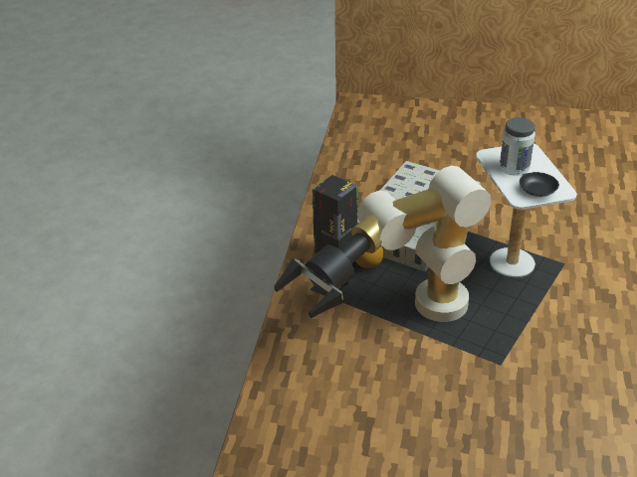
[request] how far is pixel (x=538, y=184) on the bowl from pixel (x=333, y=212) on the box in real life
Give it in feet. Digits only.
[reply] 1.4
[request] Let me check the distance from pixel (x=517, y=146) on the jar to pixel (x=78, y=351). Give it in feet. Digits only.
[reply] 5
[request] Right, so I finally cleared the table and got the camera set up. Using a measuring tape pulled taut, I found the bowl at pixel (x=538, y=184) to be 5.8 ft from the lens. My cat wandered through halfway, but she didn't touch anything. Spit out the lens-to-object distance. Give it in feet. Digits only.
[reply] 5.8
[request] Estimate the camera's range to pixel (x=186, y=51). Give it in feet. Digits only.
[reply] 13.4
